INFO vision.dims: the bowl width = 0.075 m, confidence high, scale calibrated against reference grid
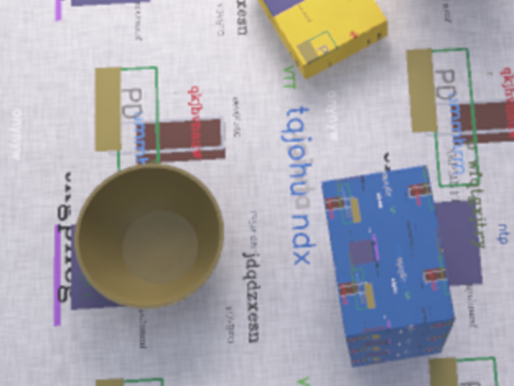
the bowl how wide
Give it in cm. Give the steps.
Actual span: about 7.5 cm (as stated)
So the width is 7.5 cm.
